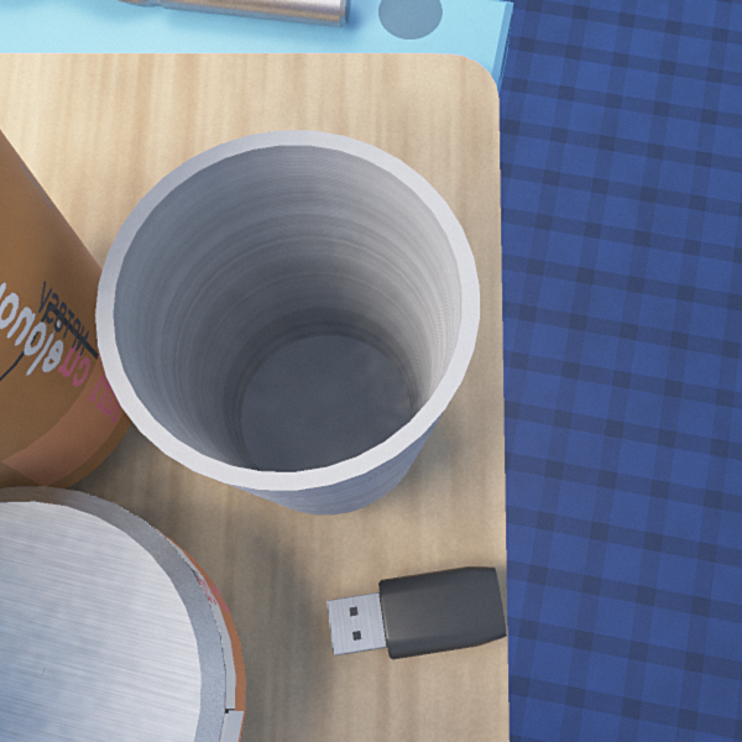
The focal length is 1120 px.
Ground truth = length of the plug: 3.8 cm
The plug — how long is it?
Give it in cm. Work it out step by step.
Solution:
Physical size ~ 3.8 cm (as stated)
No estimate is needed, so the answer is 3.8 cm.
